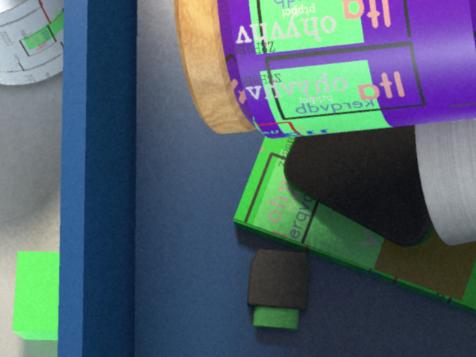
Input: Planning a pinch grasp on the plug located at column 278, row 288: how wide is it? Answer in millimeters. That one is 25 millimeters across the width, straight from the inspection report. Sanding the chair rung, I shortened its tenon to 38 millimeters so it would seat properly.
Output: 25 millimeters.
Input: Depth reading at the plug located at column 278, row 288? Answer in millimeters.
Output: 748 millimeters.
